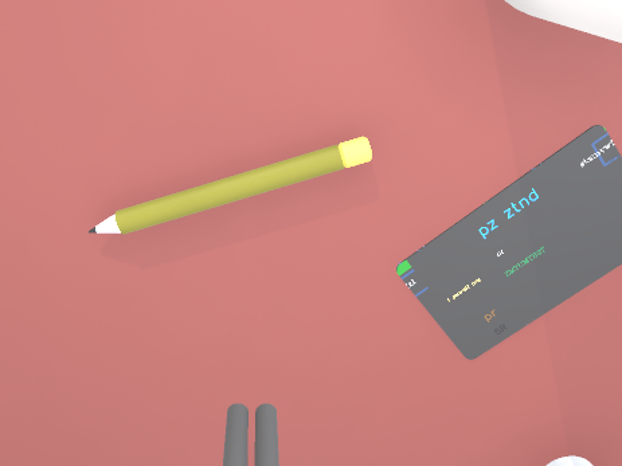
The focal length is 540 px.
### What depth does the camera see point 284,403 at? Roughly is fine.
22 centimetres

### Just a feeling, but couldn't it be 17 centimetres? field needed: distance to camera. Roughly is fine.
22 centimetres

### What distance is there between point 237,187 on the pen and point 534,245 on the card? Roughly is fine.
11 centimetres

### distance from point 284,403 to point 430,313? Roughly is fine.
7 centimetres

